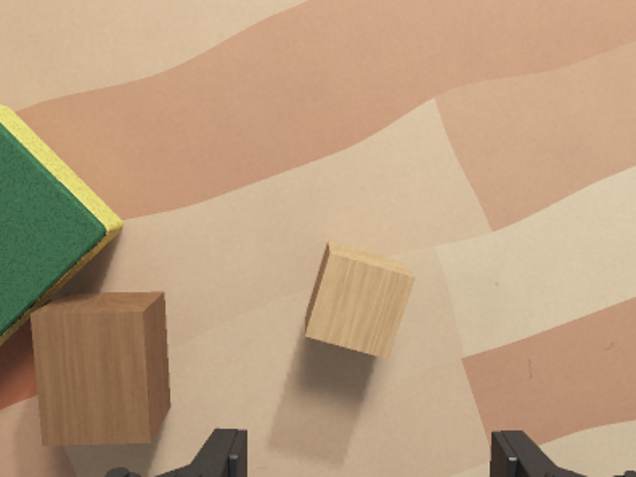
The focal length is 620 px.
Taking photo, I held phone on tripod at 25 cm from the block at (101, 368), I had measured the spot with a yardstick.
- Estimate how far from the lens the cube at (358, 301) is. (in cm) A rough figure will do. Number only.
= 25
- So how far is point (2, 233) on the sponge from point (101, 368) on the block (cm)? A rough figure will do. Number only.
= 7
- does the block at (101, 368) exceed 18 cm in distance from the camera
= yes
